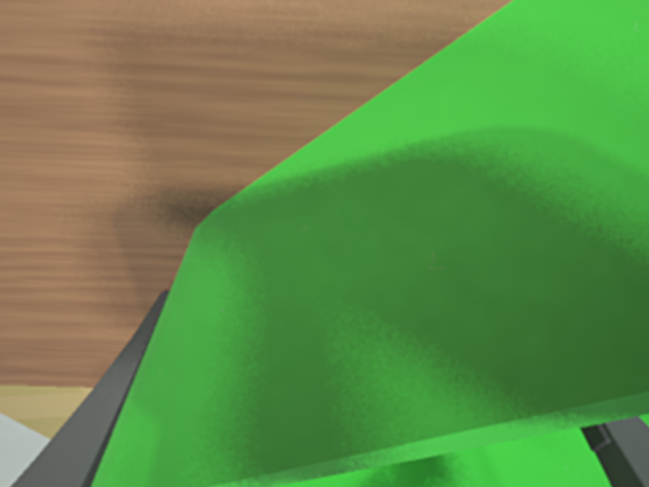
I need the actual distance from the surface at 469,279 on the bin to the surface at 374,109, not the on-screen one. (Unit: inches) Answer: 1.7 inches
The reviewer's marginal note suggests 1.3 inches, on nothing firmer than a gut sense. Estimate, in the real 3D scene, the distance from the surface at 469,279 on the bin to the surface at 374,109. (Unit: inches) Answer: 1.7 inches
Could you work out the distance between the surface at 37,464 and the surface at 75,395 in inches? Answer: 5 inches
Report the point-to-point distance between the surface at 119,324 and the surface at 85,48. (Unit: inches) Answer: 3.8 inches
